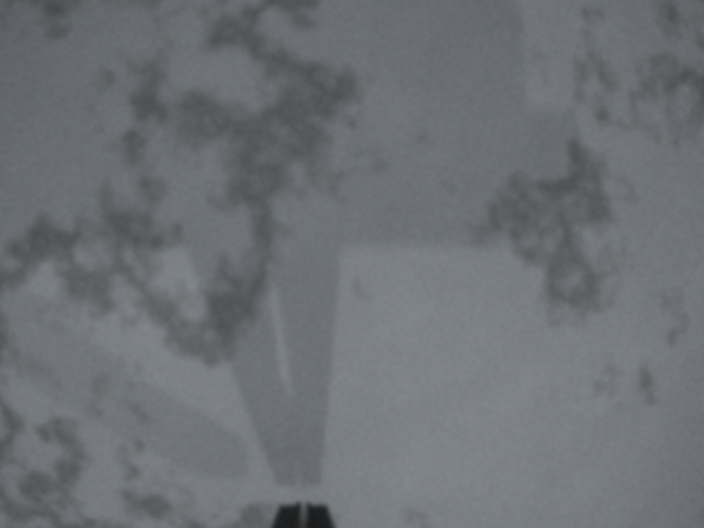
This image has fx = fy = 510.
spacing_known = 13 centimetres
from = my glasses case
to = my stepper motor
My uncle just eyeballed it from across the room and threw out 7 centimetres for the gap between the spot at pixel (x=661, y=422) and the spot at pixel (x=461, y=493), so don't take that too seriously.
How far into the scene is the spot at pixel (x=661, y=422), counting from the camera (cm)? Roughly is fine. It's roughly 11 centimetres from the lens.
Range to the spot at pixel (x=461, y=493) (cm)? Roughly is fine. It's 10 centimetres away.
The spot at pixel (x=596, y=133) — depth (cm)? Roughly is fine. Close to 10 centimetres.
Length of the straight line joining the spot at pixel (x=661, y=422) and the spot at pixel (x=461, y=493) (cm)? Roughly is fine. 5 centimetres or so.
